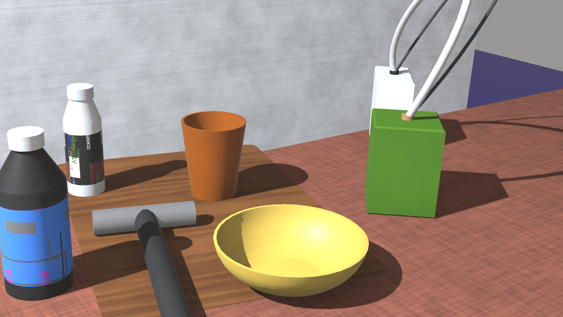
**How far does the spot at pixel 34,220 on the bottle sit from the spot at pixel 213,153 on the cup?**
256mm

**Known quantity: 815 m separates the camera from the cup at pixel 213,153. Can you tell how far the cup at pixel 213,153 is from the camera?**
About 815mm, going by the photo. Is 815 m a typo?

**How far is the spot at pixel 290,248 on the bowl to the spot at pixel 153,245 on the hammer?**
142mm

